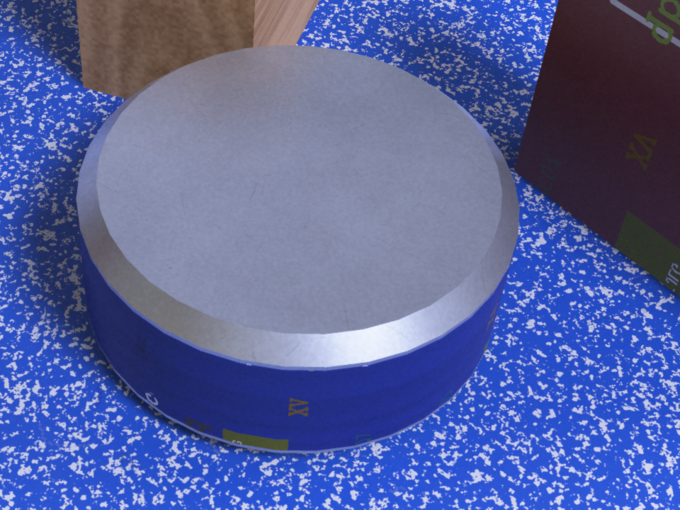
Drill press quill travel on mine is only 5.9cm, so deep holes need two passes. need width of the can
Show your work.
Distance from the camera ~ 24.0 cm
Opposite edges: (81, 249), (514, 249)
Apparent size = 514 - 81 = 433 px
Focal length ~ 1300 px
Actual size = distance from the camera * apparent size / focal length = 24.0 * 433 / 1300 = 8.0 cm
